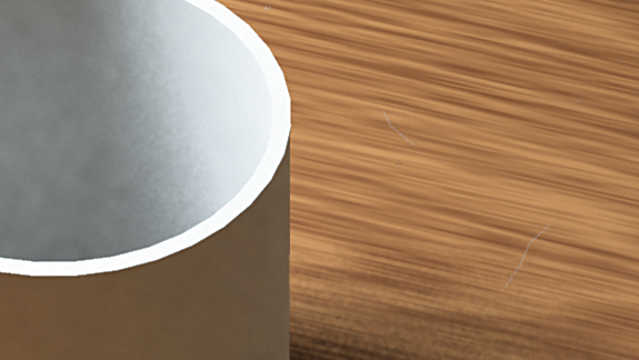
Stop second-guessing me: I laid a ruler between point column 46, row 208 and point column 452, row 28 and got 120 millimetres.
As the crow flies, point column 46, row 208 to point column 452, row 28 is 120 millimetres.
